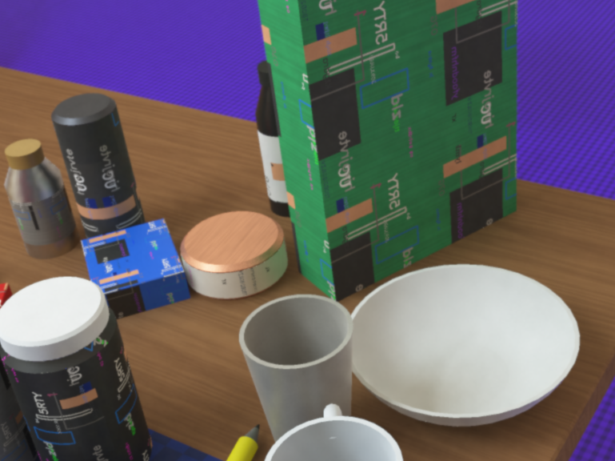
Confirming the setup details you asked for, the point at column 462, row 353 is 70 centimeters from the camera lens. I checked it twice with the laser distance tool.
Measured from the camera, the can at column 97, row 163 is 81 centimeters away.
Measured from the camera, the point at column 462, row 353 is 70 centimeters away.
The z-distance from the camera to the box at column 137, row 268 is 79 centimeters.
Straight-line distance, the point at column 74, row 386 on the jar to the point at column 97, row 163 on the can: 28 centimeters.
